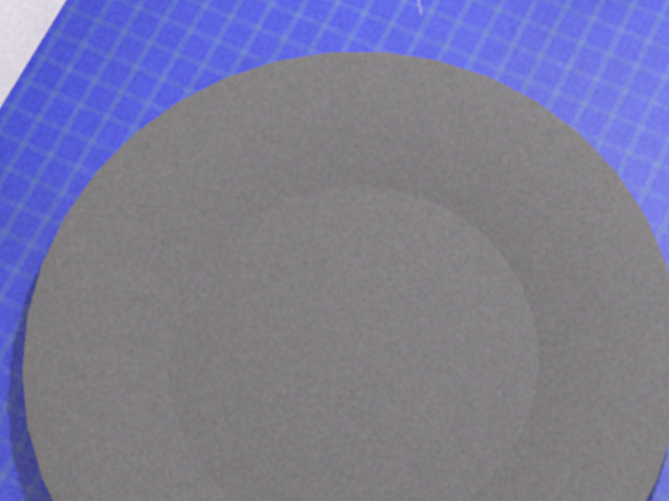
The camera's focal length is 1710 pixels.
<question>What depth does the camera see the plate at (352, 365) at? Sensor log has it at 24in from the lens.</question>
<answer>24in</answer>
